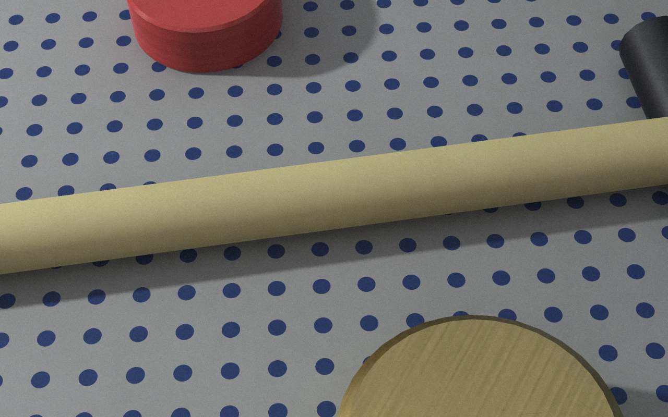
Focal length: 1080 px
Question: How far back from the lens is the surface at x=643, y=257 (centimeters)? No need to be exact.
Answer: 38 centimeters

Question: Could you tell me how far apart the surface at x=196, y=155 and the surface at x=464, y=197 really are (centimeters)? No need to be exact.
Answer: 11 centimeters

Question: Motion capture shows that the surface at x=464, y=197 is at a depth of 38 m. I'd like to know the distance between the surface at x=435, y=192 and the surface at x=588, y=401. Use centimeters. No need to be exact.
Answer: 10 centimeters

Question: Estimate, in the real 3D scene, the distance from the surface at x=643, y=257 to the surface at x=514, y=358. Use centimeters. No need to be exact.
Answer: 9 centimeters

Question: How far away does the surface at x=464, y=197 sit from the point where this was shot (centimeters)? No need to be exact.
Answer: 38 m can't be right. It looks like about 38 centimeters.

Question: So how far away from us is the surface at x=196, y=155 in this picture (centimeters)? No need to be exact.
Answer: 42 centimeters

